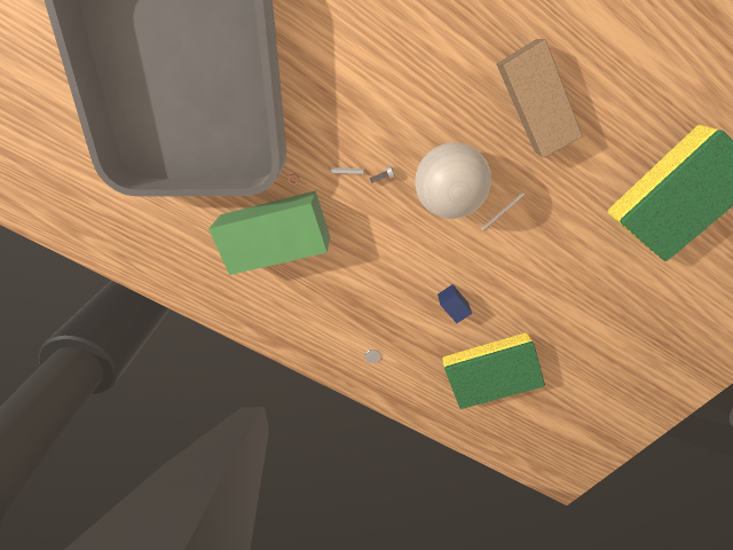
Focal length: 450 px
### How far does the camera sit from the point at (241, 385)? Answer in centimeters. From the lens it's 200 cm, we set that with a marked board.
200

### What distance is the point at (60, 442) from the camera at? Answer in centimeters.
218.2

